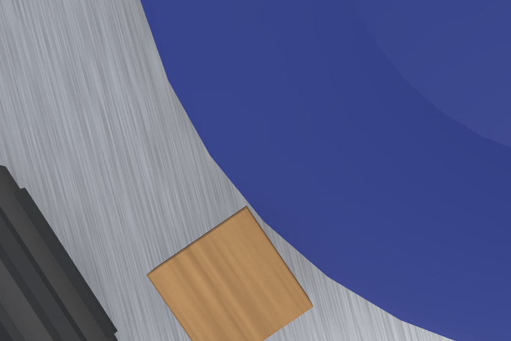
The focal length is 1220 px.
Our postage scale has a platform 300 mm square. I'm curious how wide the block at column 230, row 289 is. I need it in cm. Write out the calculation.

Depth ≈ 28.5 cm
Edge pixels: (179, 324), (280, 255)
Size in the image = √((280 - 179)² + (324 - 255)²) = 122 px
Actual size = depth × size in the image / focal length = 28.5 × 122 / 1220 = 2.9 cm
